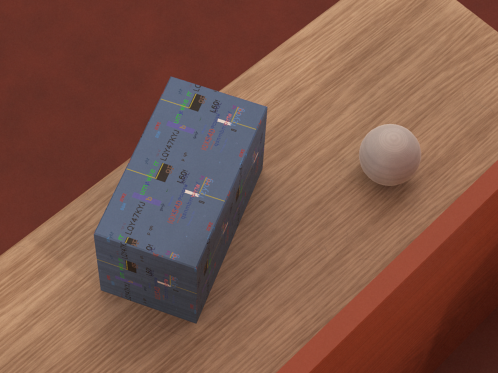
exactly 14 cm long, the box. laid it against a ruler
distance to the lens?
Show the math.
True span = 14.0 cm (your figure)
Edges: (135, 302), (224, 93)
Span in the image = sqrt((224 - 135)^2 + (302 - 93)^2) = 227 px
Focal length ≈ 1360 px
Depth = focal length * true span / span in the image = 1360 * 14.0 / 227 = 83.9 cm
